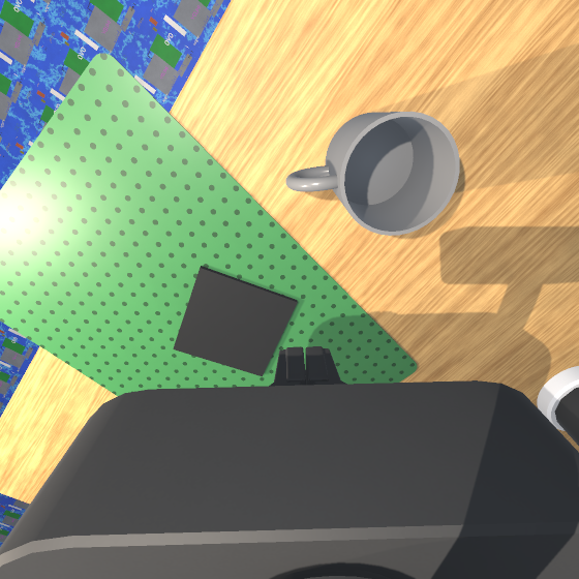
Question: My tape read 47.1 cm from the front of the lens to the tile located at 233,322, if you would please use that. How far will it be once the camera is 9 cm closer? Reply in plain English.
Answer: That comes to 38.1 cm.

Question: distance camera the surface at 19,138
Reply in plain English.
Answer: Depth: 136.9 cm.

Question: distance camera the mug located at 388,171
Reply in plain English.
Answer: The depth is 39.6 cm.

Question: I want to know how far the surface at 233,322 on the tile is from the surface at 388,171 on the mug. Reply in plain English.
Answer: Straight line: 26.3 cm.

